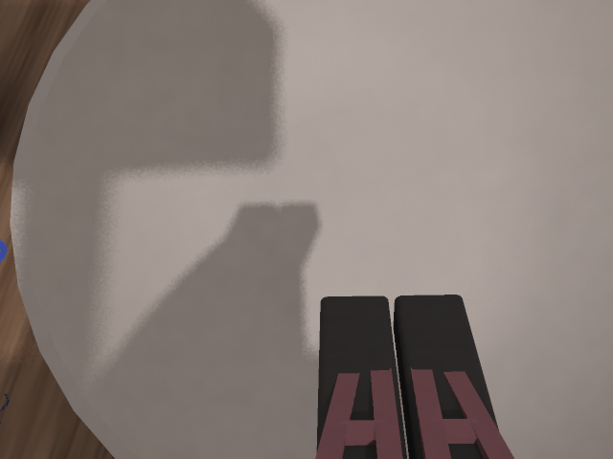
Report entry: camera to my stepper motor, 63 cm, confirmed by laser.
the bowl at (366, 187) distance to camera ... 17.6 cm.
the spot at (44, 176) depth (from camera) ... 14.2 cm.
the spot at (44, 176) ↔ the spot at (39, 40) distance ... 7.3 cm.
